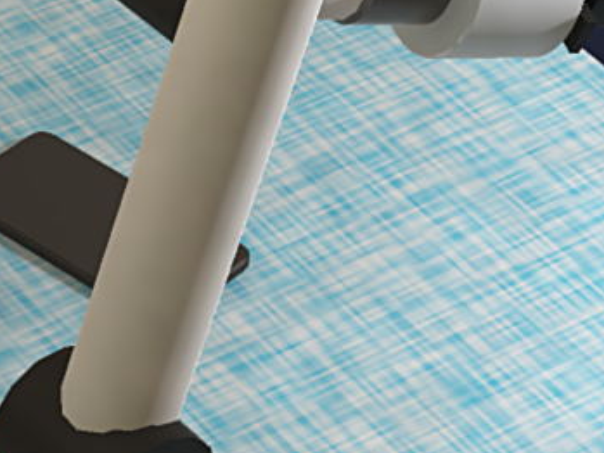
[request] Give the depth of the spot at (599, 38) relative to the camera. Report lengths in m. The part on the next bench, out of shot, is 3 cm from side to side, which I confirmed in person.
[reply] Measured from the camera, the spot at (599, 38) is 3.16 m away.
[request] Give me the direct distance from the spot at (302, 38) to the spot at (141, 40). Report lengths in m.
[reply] Going straight from the spot at (302, 38) to the spot at (141, 40) covers 0.58 m.
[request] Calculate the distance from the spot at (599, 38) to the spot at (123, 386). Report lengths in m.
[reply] The segment joining the spot at (599, 38) and the spot at (123, 386) has a length of 1.85 m.
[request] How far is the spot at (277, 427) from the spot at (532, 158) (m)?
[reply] Measured point to point, the spot at (277, 427) and the spot at (532, 158) are 0.25 m apart.
